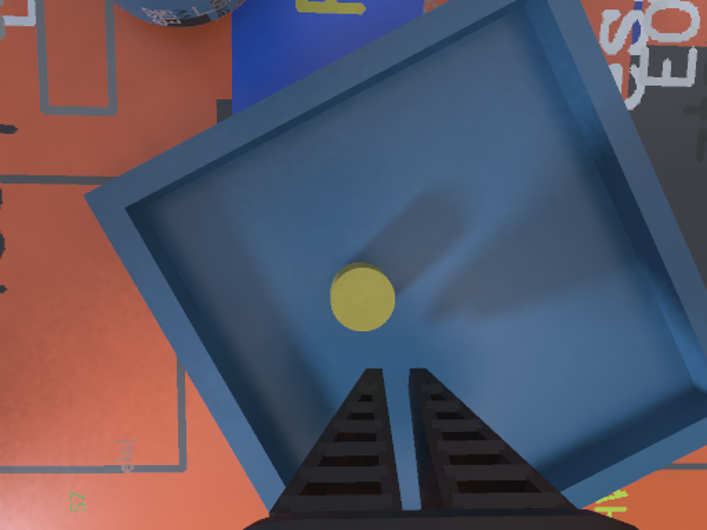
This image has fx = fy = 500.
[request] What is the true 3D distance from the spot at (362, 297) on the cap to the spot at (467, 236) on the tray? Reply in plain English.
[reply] Somewhere around 3.9 centimetres.
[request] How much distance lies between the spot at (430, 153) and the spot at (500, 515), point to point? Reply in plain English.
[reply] Straight line: 10 centimetres.
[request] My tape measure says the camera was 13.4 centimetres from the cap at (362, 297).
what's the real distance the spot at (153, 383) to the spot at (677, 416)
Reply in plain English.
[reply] It comes to 16.1 centimetres.
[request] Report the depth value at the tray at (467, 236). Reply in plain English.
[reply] The camera is 14.9 centimetres from the tray at (467, 236).
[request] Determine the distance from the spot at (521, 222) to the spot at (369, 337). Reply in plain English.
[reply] Straight line: 5.7 centimetres.
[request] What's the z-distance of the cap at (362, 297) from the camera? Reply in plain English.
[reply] From what you told me, 13.4 centimetres.
